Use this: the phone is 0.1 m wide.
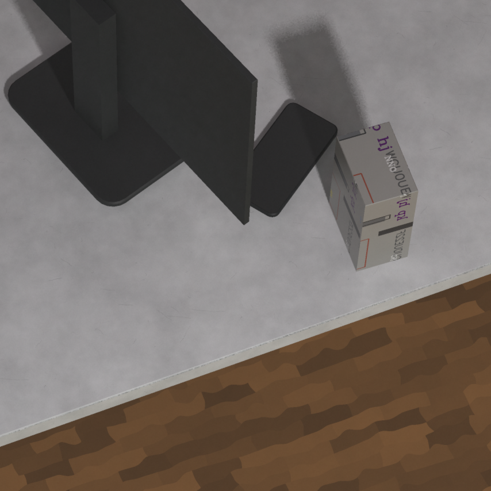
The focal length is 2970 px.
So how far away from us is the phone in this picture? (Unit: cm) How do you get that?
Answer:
Physical span = 10.0 cm (as stated)
Endpoints: (260, 141), (306, 176)
Span in the image = √((306 − 260)² + (176 − 141)²) = 58 px
Depth = focal length × physical span ÷ span in the image = 2970 × 10.0 ÷ 58 = 512.1 cm
